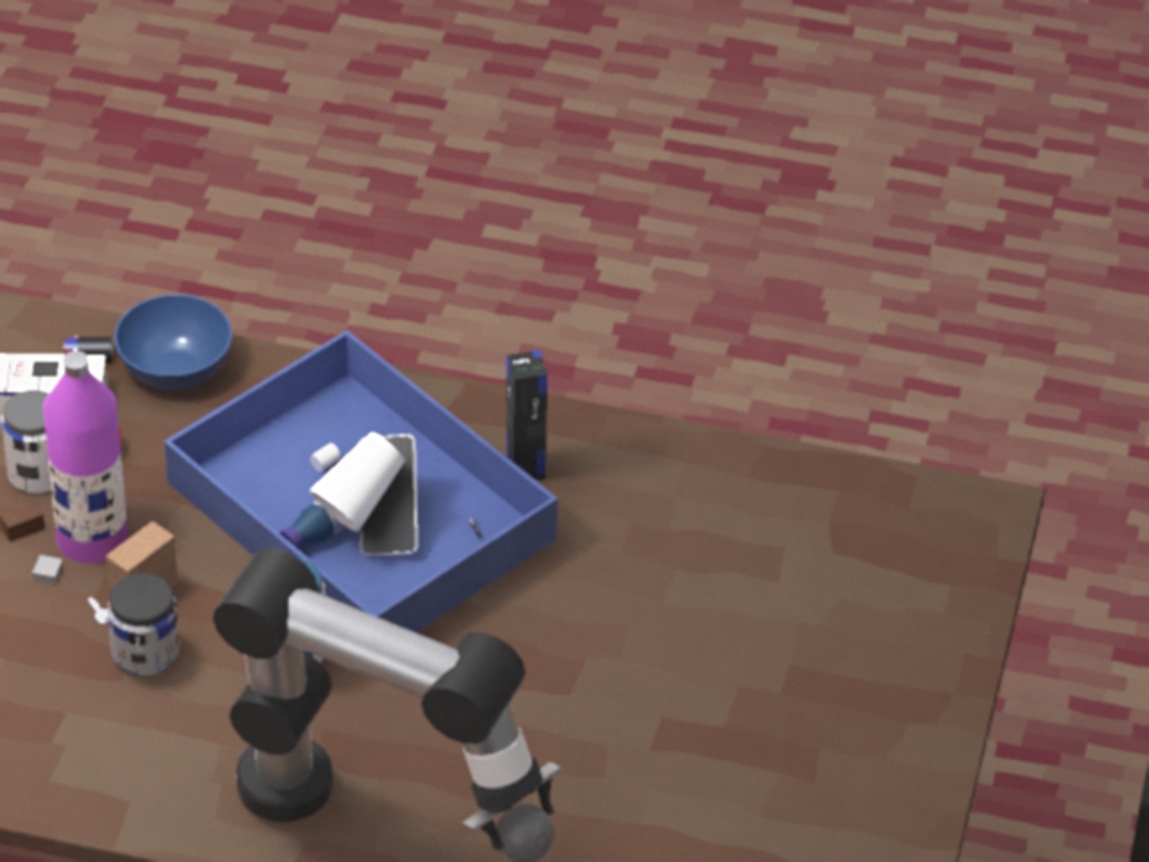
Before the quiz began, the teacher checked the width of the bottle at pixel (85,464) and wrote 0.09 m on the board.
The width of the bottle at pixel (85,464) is 0.09 m.
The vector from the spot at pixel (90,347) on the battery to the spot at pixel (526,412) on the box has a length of 0.63 m.
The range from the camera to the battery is 5.66 m.
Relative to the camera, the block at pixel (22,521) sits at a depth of 5.43 m.
